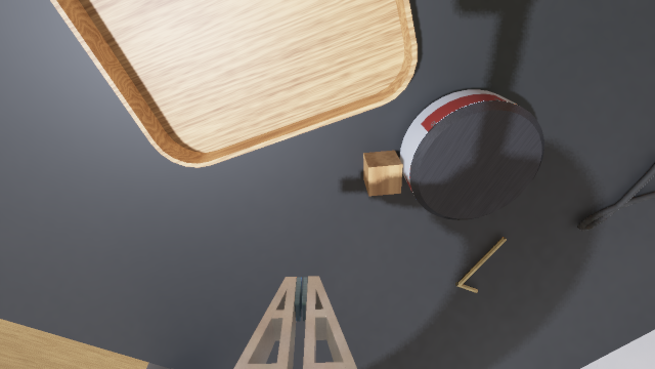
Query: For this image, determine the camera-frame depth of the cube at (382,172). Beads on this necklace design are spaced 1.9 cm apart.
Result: 20.7 cm.
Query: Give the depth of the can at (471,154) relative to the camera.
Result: 18.9 cm.
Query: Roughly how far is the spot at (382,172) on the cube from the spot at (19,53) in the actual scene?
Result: 22.8 cm.
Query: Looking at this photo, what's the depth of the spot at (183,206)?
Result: 24 cm.
